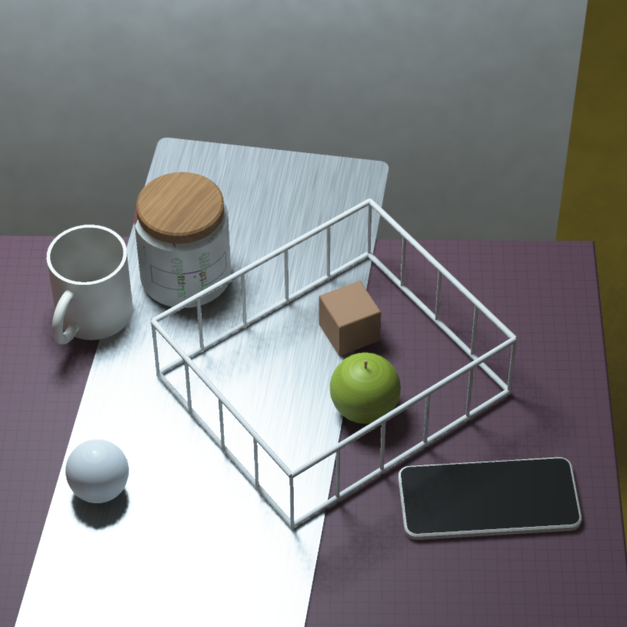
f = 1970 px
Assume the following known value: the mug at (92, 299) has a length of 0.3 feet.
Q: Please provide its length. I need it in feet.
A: 0.3 feet
